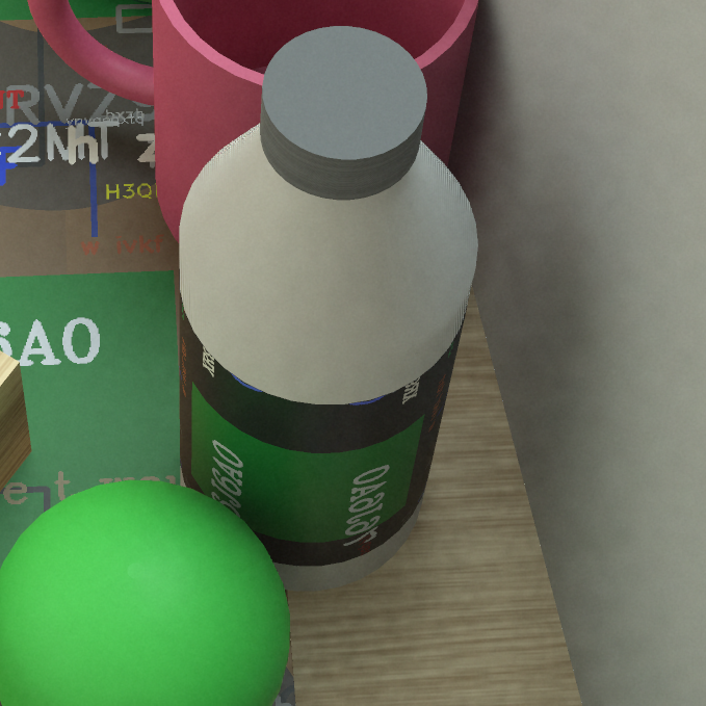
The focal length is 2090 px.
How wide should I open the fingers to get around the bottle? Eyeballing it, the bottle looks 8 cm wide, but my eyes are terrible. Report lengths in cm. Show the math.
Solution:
Distance ≈ 42.3 cm
Endpoints: (179, 308), (466, 308)
Apparent span = 466 − 179 = 287 px
True span = distance × apparent span / focal length = 42.3 × 287 / 2090 = 5.8 cm
